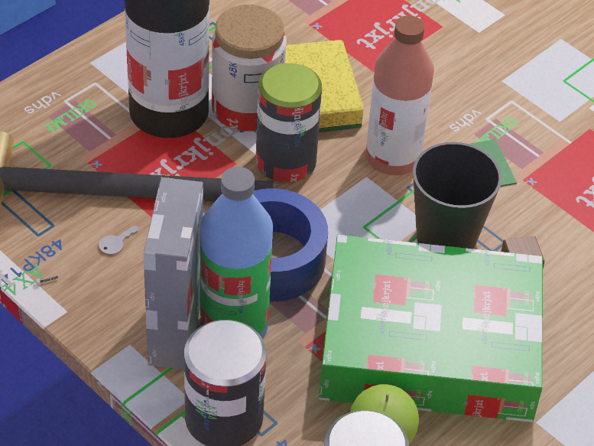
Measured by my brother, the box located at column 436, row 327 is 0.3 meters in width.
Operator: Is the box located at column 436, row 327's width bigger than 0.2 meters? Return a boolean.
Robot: True
